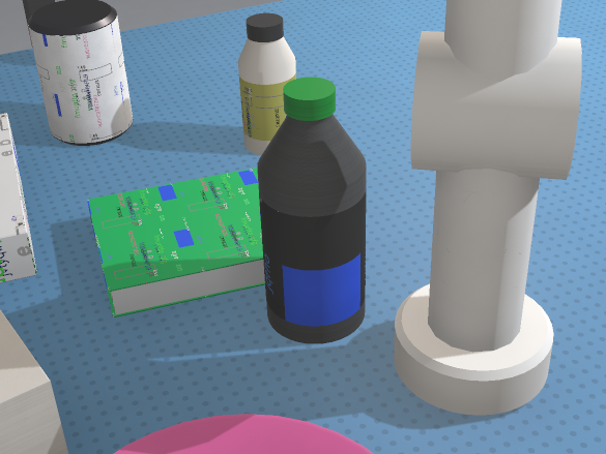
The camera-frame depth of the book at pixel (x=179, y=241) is 65.6 centimeters.
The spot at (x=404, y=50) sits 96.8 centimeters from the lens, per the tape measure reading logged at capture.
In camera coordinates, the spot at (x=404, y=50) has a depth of 96.8 centimeters.
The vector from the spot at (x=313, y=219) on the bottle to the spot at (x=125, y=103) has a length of 34.1 centimeters.
